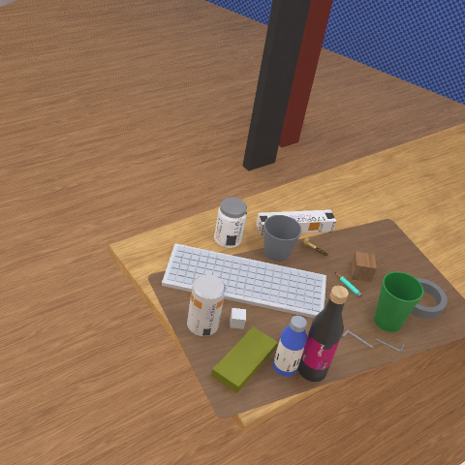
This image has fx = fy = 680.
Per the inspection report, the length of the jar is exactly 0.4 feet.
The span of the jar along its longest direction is 0.4 feet.
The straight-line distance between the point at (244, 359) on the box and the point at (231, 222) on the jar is 1.2 feet.
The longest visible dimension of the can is 0.4 feet.
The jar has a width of 0.2 feet.
